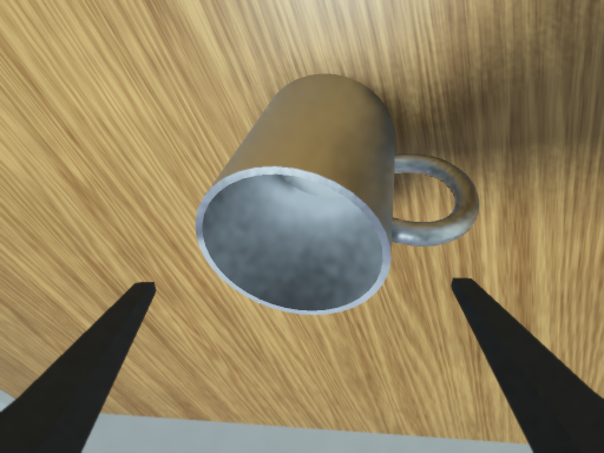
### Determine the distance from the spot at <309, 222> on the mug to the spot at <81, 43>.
Between the spot at <309, 222> on the mug and the spot at <81, 43>, the distance is 16.7 centimetres.

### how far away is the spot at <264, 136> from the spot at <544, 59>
The vector from the spot at <544, 59> to the spot at <264, 136> has a length of 13.5 centimetres.

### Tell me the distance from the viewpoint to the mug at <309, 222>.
Relative to the camera, the mug at <309, 222> sits at a depth of 22.2 centimetres.

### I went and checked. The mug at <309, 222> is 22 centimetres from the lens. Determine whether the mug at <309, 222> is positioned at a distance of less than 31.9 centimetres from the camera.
yes

